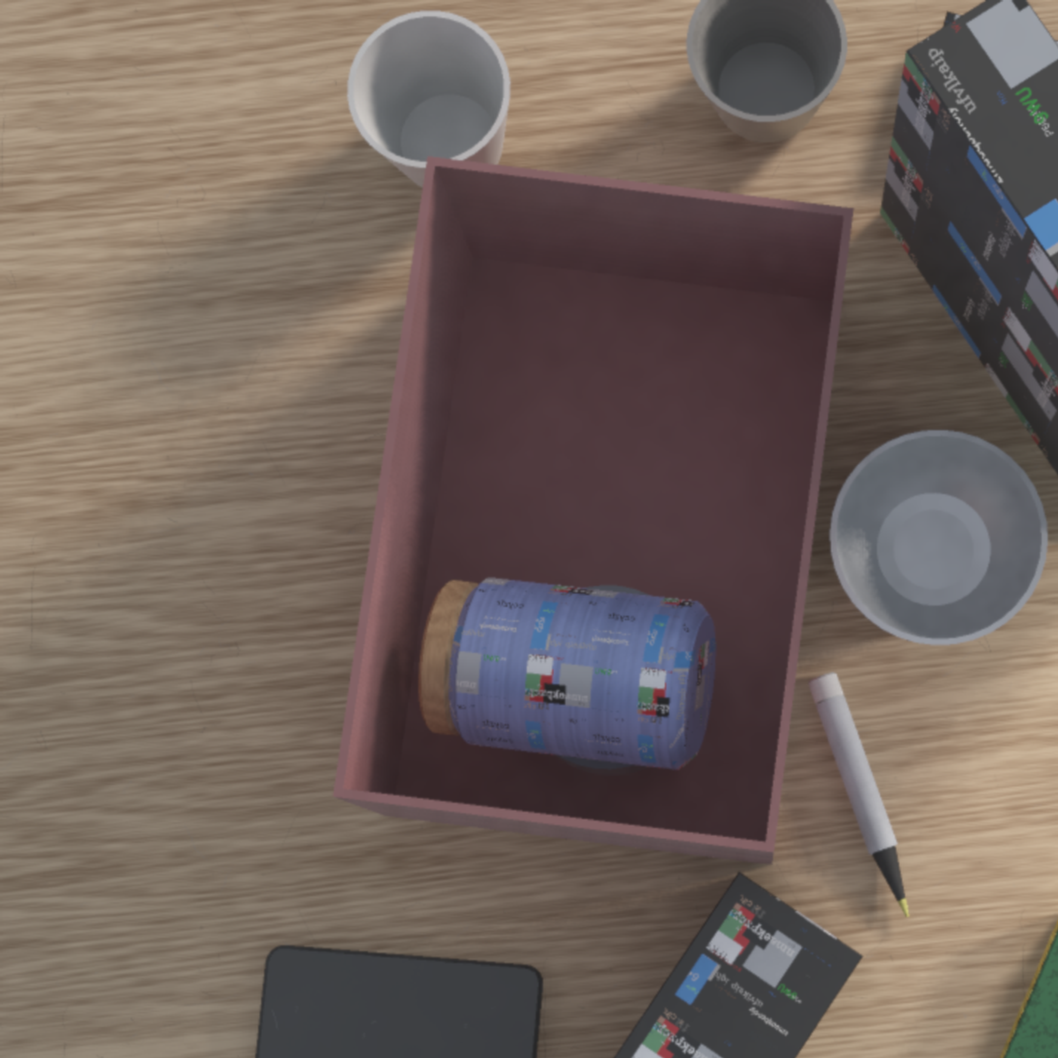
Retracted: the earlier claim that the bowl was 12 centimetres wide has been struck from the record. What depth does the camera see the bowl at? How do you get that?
Physical span ≈ 10.9 cm
Opposite edges: (831, 537), (1046, 537)
Span in pixels = 1046 − 831 = 215 px
Focal length ≈ 2710 px
Distance from the camera = focal length × physical span / span in pixels = 2710 × 10.9 / 215 = 137.4 cm
